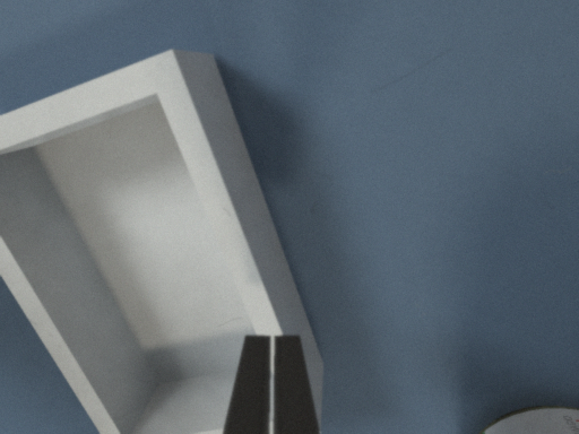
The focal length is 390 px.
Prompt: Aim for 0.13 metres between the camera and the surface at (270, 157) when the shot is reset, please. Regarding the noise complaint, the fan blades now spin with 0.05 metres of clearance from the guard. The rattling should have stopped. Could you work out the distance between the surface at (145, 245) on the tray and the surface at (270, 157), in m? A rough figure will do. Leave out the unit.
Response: 0.05

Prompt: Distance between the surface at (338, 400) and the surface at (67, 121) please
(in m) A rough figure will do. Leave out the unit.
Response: 0.12

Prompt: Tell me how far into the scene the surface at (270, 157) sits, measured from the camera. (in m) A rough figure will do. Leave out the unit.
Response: 0.11

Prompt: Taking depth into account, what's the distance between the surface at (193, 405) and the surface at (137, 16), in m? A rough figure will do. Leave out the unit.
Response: 0.12

